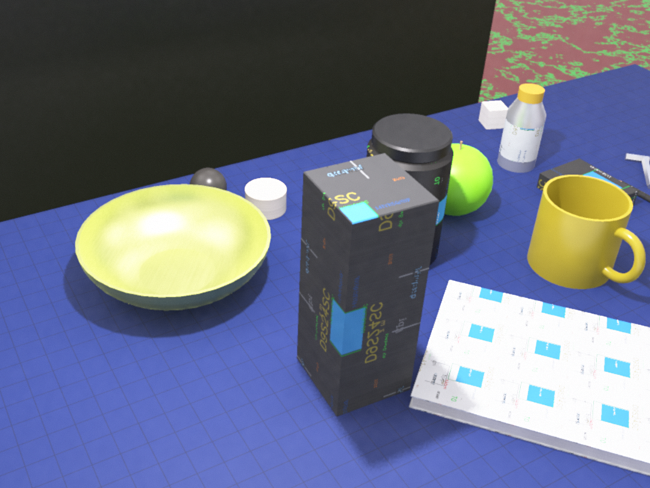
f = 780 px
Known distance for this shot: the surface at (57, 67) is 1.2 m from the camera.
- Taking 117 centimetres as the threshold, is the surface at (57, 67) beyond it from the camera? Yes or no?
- yes
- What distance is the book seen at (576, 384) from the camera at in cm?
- 70 centimetres
